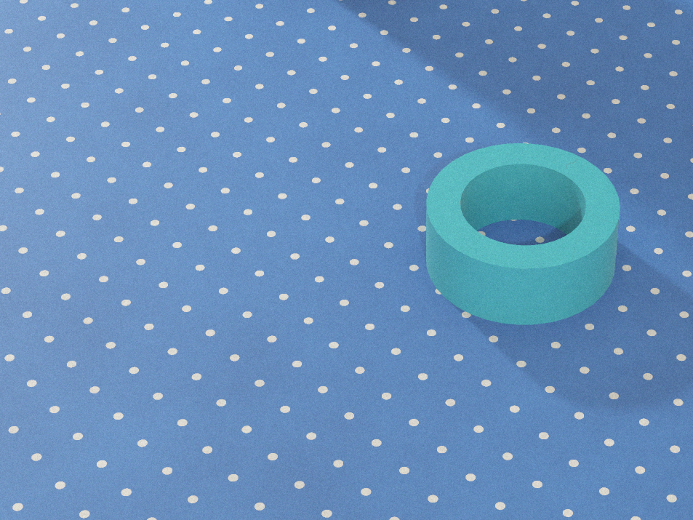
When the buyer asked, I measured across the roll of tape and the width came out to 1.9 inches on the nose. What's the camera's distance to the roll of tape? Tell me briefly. The z-distance from the camera to the roll of tape is 20.6 inches.
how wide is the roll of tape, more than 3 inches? no
